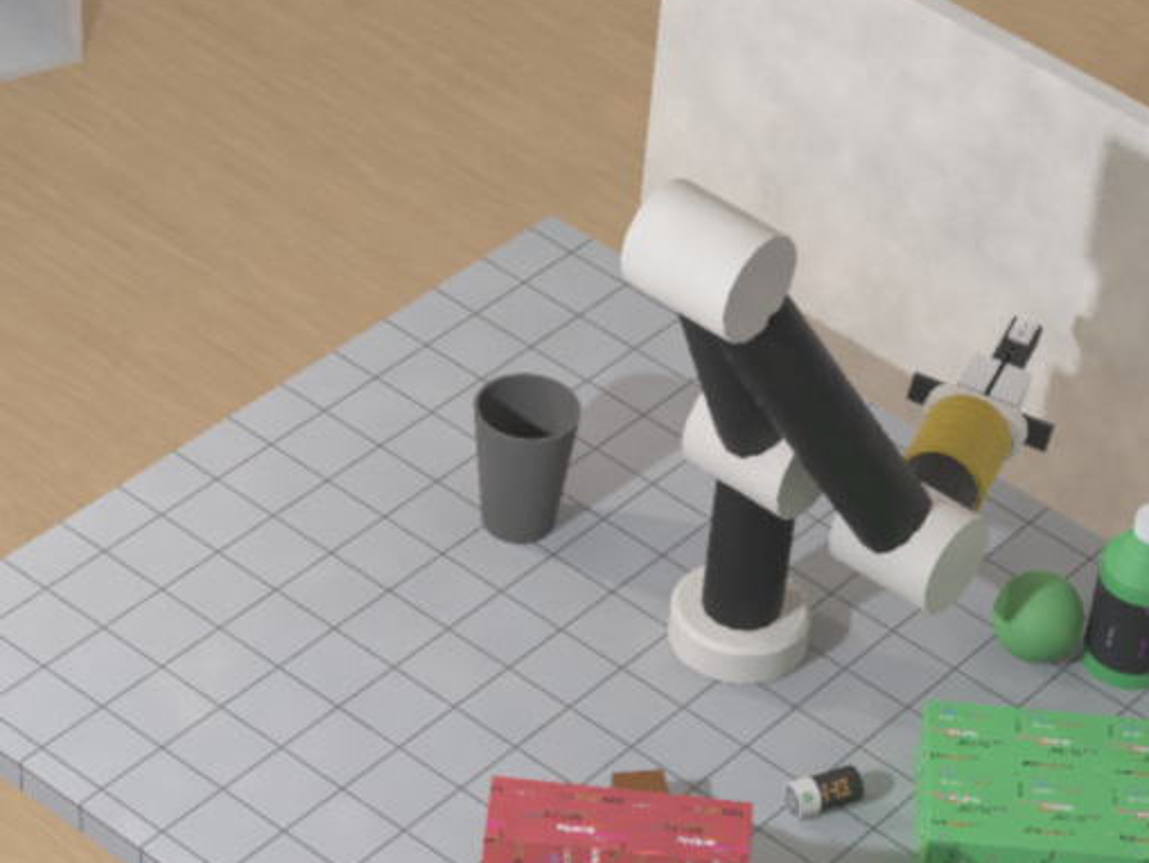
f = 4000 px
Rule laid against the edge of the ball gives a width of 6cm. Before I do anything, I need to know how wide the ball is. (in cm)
6 cm

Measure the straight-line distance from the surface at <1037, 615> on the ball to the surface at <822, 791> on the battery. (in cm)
21 cm

